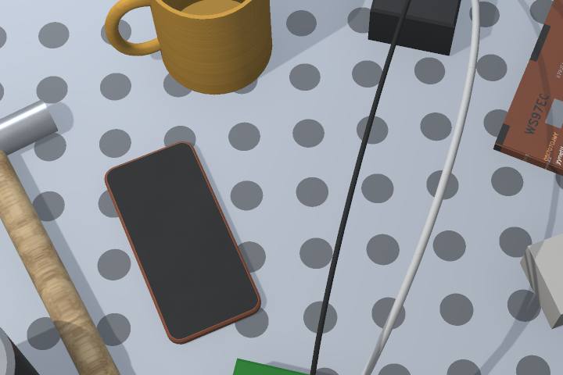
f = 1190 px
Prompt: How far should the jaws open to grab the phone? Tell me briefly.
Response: The width across the phone works out to 2.8 inches.

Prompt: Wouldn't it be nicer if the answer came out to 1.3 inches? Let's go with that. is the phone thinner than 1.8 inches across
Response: no

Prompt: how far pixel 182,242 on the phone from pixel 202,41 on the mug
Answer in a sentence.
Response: The vector from pixel 182,242 on the phone to pixel 202,41 on the mug has a length of 5.8 inches.

